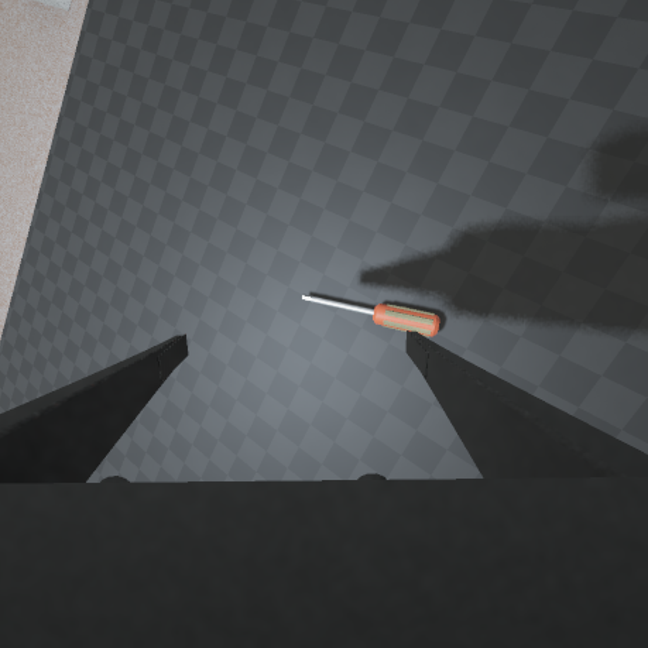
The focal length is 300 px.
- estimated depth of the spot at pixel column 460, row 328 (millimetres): 258
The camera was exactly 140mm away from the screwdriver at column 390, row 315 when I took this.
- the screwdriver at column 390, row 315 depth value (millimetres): 140
